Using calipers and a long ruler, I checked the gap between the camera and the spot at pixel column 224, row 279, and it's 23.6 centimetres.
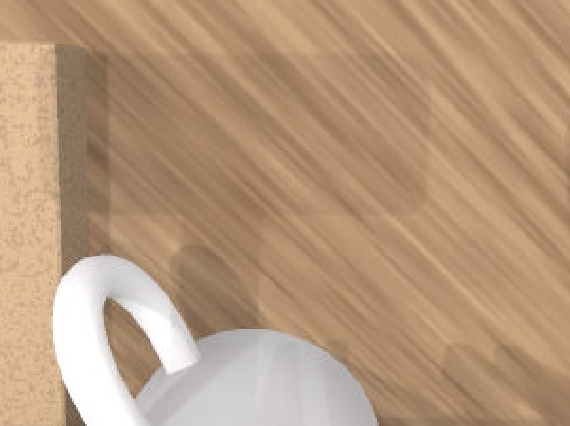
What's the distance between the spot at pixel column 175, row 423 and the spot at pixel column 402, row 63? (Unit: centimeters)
Approximately 12.4 centimetres
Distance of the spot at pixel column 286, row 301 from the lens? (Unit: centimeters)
Approximately 23.5 centimetres
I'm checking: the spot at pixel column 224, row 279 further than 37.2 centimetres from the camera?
Nope
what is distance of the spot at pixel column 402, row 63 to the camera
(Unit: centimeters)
Approximately 21.8 centimetres
